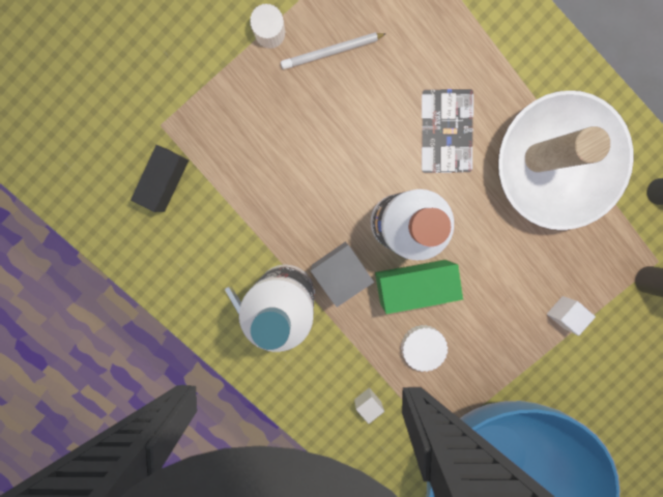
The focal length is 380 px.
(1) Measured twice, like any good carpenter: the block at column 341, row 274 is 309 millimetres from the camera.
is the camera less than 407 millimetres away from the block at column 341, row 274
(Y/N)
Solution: Y
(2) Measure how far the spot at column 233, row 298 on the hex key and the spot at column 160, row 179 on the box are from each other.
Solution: approx. 117 millimetres
